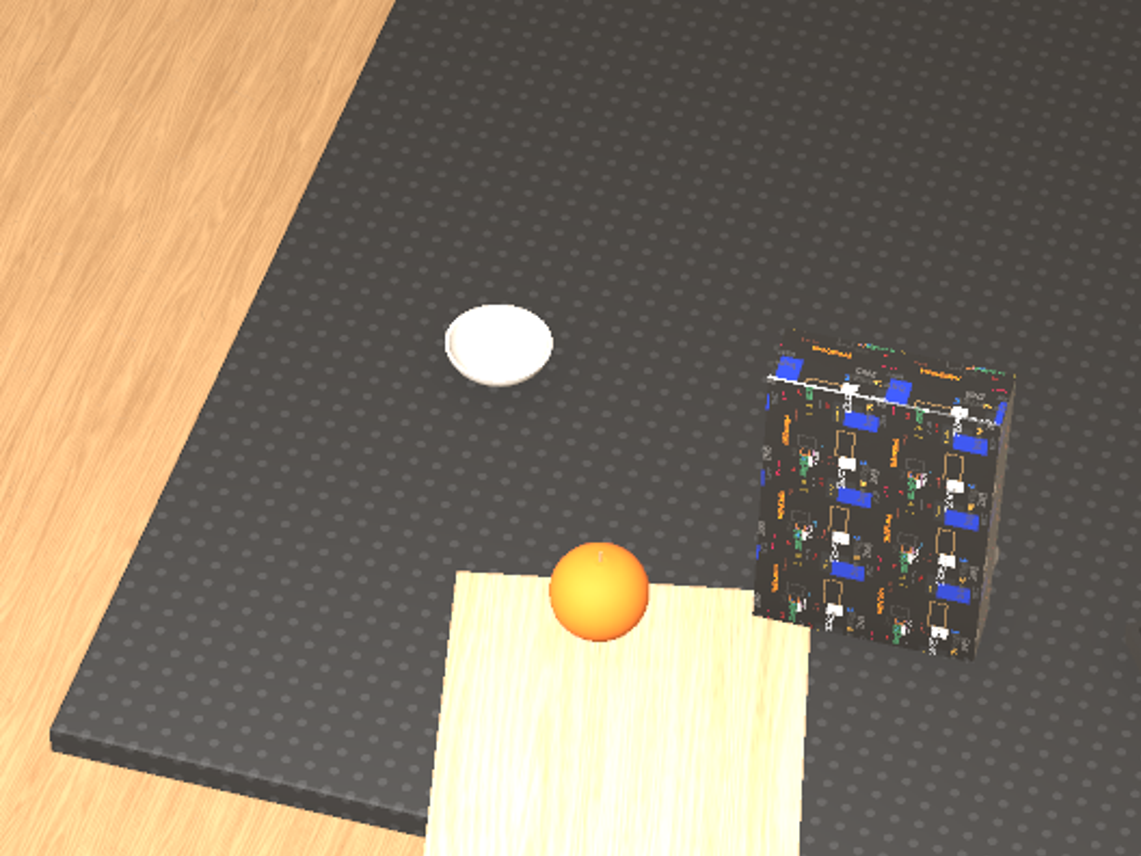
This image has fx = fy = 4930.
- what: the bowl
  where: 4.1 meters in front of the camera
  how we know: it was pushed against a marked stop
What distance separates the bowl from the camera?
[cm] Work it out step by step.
Depth: about 410.0 cm (from the question)
So the depth is 410.0 cm.
